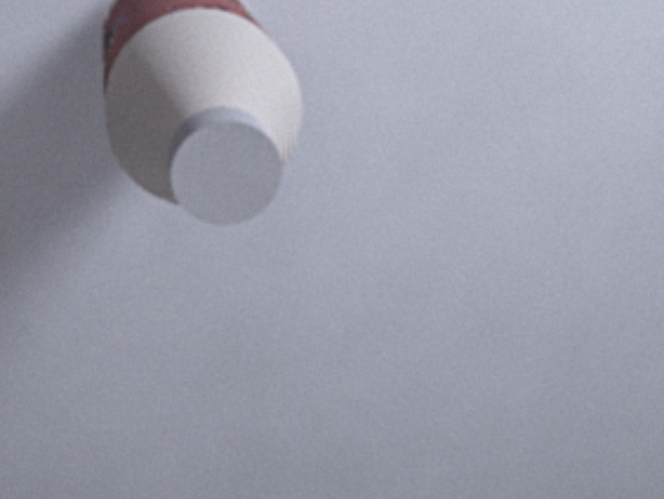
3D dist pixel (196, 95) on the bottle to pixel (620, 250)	30.1 centimetres
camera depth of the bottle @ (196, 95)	24.4 centimetres
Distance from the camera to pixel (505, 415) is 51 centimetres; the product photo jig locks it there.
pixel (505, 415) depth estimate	51 centimetres
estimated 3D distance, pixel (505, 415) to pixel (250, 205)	31.1 centimetres
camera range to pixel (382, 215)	43.6 centimetres
